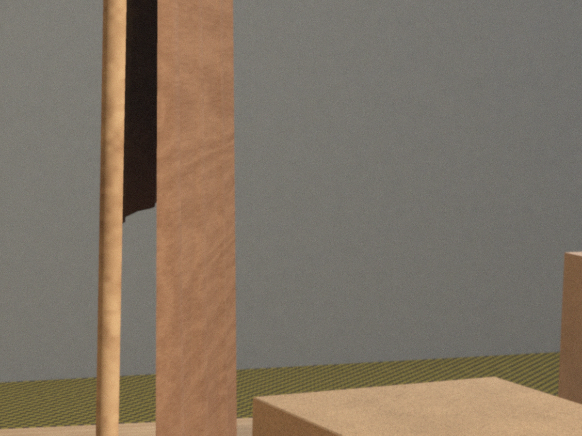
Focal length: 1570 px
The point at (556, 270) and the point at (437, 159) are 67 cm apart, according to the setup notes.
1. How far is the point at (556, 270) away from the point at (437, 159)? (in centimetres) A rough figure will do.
67 cm, as you mentioned.
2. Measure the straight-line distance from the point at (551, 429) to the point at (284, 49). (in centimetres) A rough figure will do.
Straight line: 431 cm.
